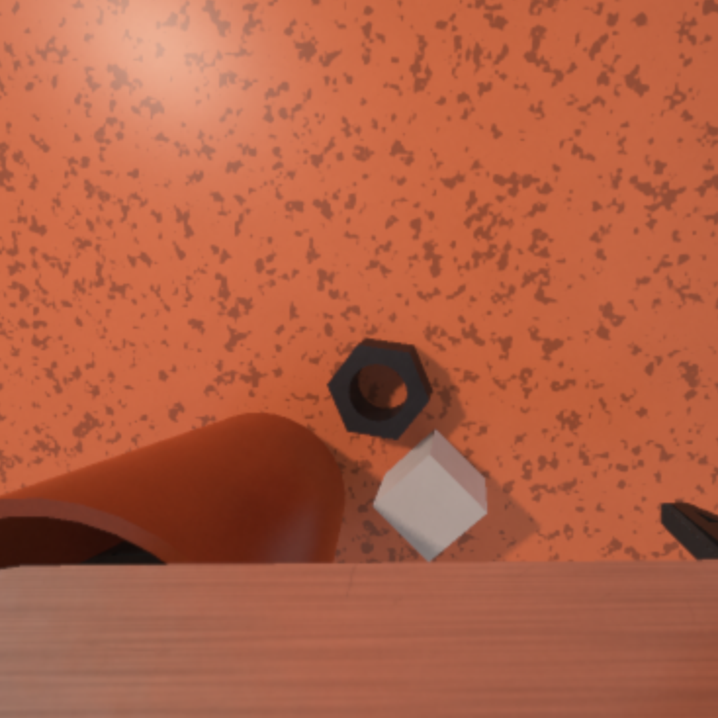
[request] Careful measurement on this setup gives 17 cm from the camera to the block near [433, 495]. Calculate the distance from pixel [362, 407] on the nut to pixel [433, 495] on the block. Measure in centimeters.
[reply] 3.9
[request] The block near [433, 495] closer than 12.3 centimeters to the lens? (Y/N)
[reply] N.
